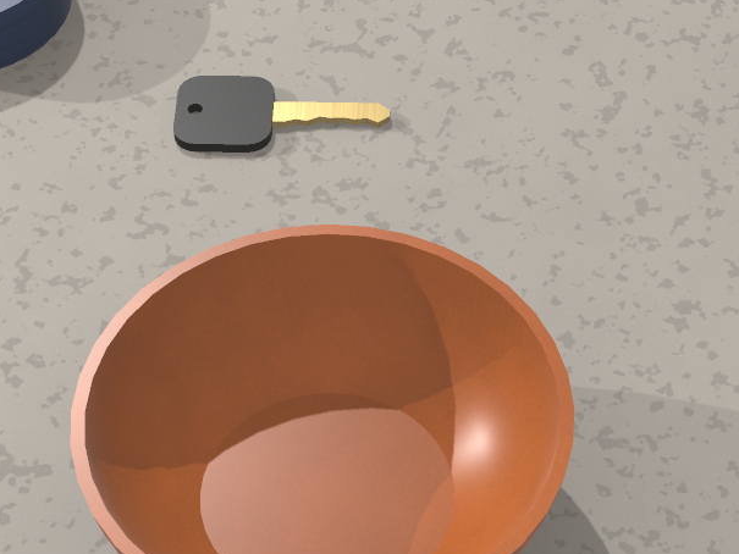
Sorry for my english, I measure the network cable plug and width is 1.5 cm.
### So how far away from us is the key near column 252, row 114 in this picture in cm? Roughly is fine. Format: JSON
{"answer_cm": 54}

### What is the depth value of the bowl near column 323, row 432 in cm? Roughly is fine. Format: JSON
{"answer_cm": 47}

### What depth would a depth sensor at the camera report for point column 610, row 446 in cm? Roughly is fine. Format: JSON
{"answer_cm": 47}

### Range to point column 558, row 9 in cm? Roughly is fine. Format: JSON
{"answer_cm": 57}

